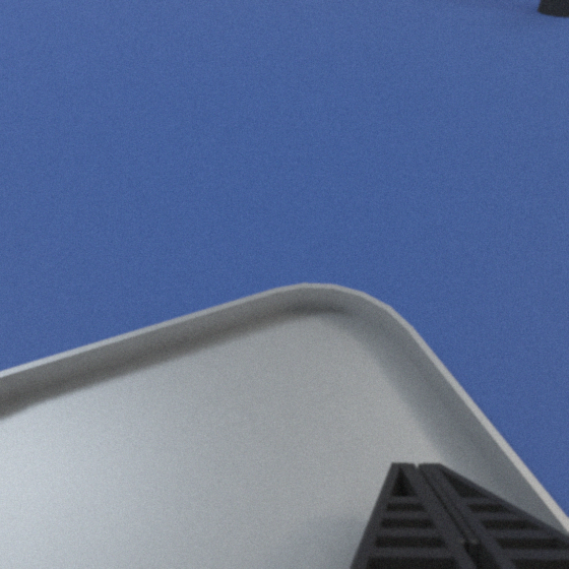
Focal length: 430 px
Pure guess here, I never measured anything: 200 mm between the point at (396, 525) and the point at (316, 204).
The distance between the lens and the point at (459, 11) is 449 mm.
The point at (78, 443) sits 120 mm from the camera.
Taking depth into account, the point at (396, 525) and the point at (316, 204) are 153 mm apart.
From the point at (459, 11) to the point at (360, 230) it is 395 mm.
